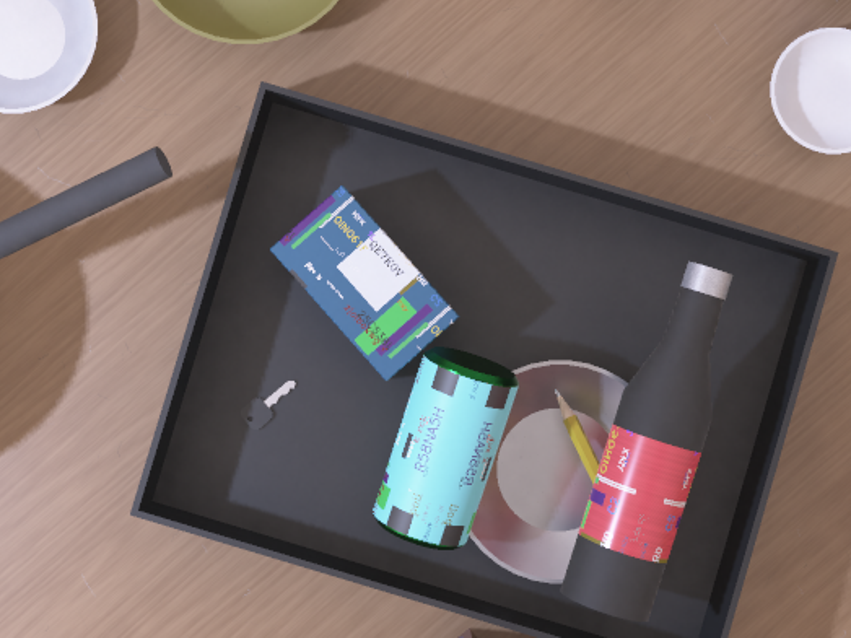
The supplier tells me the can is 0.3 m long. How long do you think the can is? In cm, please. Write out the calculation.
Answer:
Actual size ≈ 30.0 cm (from the question)
No estimate is needed, so the answer is 30.0 cm.
